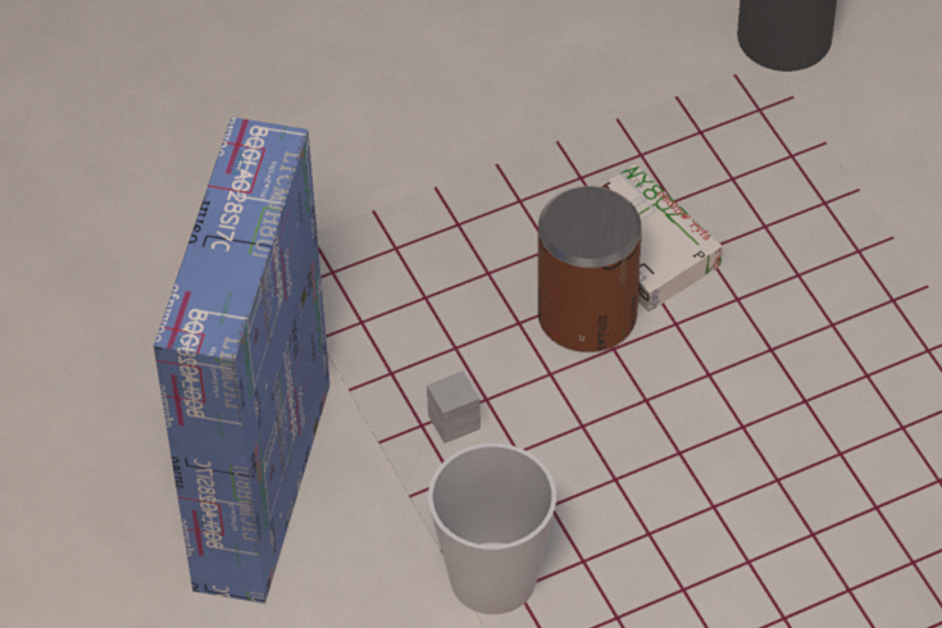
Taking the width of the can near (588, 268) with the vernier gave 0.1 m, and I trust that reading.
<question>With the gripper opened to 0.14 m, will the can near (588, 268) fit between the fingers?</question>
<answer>Yep</answer>
